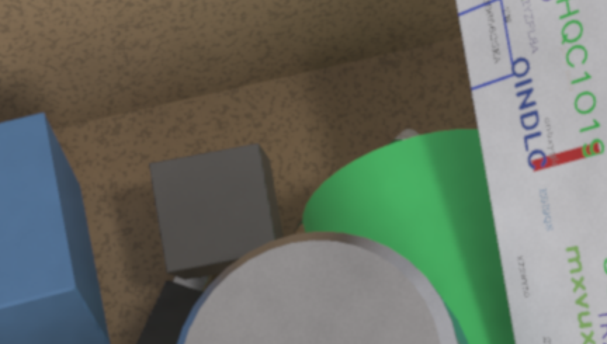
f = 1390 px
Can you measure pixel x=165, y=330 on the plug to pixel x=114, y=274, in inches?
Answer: around 1.4 inches
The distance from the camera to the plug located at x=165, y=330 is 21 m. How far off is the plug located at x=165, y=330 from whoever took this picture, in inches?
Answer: That 21 m doesn't fit this picture. I'd estimate 20.6 inches.
